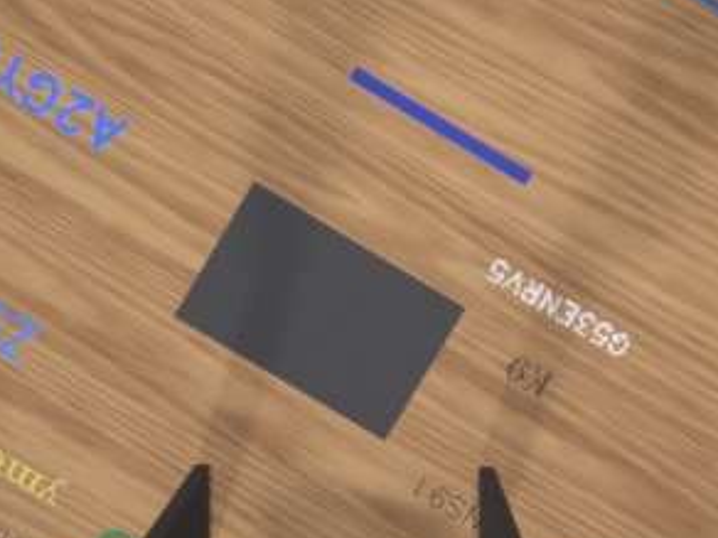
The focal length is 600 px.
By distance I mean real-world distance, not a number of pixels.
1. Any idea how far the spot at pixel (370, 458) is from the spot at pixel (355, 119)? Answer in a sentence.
A straight line from the spot at pixel (370, 458) to the spot at pixel (355, 119) would be 85 millimetres long.
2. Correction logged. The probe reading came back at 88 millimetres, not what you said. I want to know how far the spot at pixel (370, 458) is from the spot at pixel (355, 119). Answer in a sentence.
The distance from the spot at pixel (370, 458) to the spot at pixel (355, 119) is 88 millimetres.
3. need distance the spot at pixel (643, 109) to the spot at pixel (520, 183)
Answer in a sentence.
A straight line from the spot at pixel (643, 109) to the spot at pixel (520, 183) would be 36 millimetres long.
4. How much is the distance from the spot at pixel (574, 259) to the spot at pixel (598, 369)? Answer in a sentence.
The Euclidean distance from the spot at pixel (574, 259) to the spot at pixel (598, 369) measures 30 millimetres.
